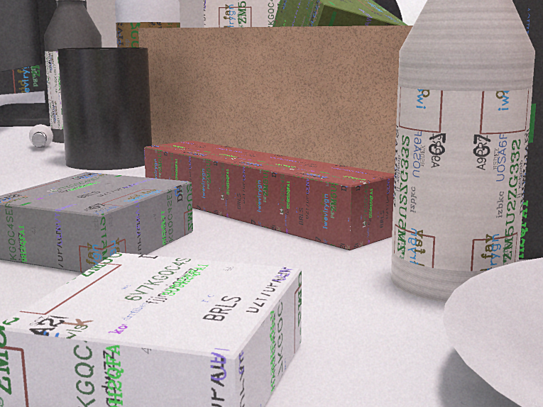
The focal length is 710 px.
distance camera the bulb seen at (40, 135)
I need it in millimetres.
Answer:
about 710 millimeters
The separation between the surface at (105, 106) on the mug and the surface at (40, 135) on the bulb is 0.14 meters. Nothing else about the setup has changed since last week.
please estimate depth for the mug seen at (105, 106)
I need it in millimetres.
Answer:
about 608 millimeters
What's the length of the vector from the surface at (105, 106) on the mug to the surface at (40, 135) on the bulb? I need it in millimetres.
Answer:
140 millimeters
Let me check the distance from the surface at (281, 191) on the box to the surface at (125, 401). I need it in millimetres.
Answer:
about 228 millimeters
